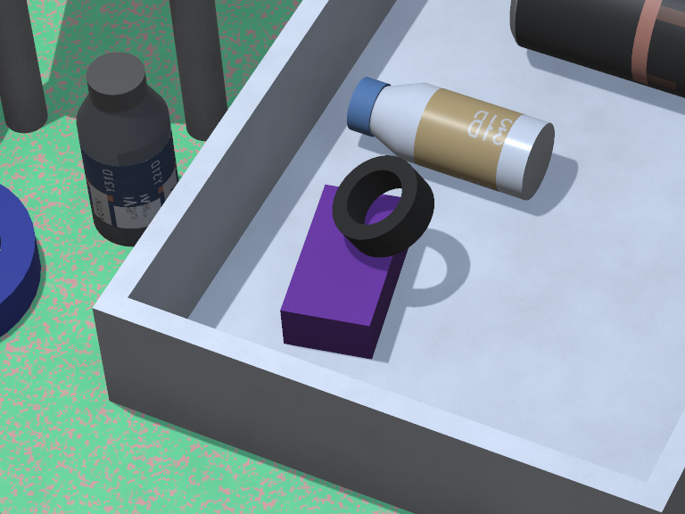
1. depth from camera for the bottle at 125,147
approximately 1.54 m
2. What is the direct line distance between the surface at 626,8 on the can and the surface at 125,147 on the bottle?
approximately 0.28 m
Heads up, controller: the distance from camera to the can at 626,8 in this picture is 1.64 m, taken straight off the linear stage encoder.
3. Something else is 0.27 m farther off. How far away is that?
1.91 m
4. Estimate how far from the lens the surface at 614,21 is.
approximately 1.64 m
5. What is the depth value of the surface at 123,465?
approximately 1.54 m
